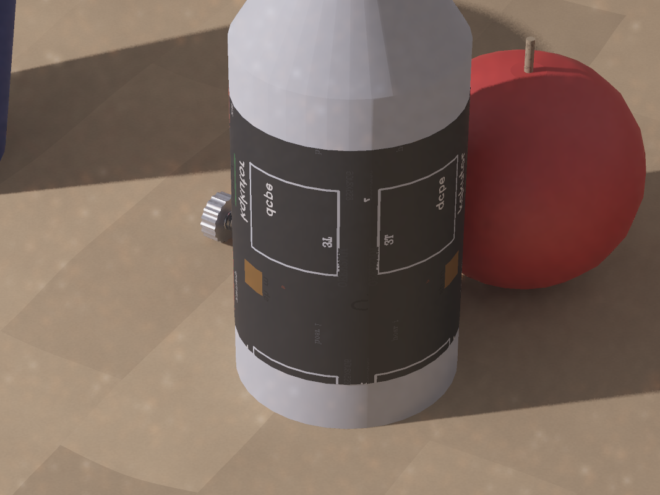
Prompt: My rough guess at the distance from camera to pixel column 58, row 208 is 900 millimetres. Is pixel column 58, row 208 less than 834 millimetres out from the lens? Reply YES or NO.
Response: YES

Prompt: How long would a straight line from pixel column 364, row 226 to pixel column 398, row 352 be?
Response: about 43 millimetres

